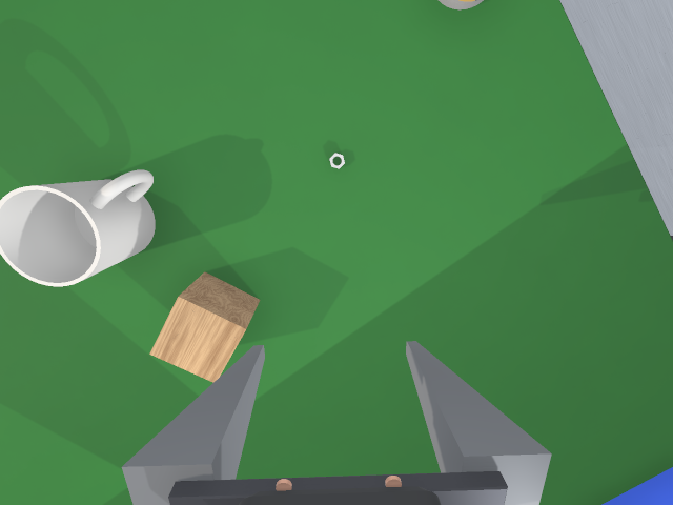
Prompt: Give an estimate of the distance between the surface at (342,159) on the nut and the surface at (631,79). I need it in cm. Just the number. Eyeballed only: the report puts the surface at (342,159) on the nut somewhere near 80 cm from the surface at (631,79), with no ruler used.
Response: 63

